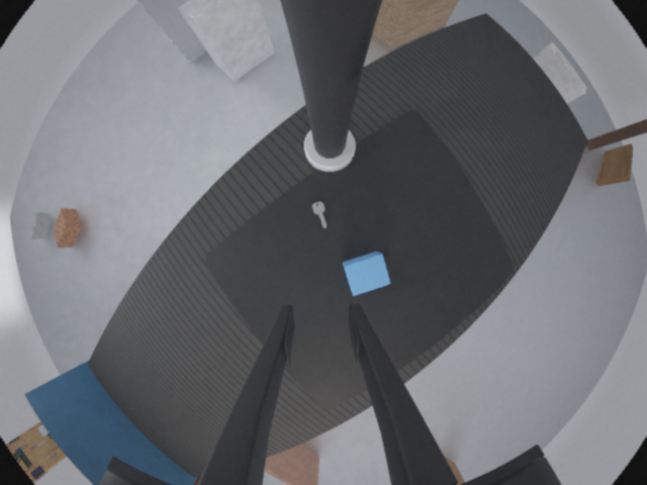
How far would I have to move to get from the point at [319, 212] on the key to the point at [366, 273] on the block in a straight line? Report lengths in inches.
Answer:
Approx. 5.2 inches.
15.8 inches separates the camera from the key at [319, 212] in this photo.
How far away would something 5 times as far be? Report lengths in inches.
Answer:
79 inches.
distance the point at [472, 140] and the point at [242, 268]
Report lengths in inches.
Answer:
Approx. 21 inches.
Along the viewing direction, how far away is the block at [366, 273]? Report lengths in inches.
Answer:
Approx. 13.9 inches.
